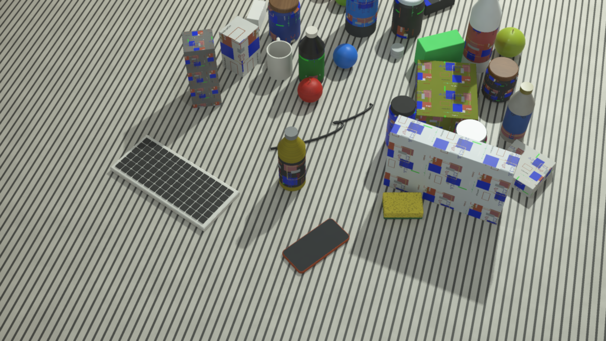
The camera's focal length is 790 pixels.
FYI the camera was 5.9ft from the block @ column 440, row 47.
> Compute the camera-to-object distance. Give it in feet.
5.9ft.
